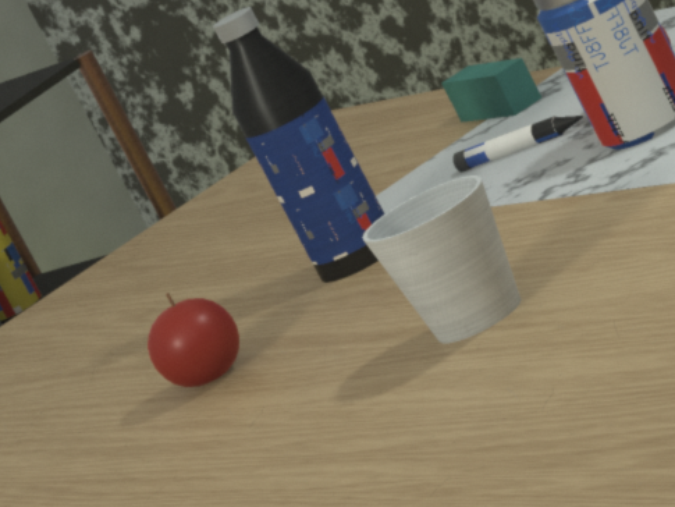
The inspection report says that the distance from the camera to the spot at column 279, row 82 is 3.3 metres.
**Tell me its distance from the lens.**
The depth is 3.3 metres.

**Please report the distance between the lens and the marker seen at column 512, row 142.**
The camera is 3.46 metres from the marker seen at column 512, row 142.

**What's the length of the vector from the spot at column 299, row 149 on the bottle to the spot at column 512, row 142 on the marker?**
0.25 metres

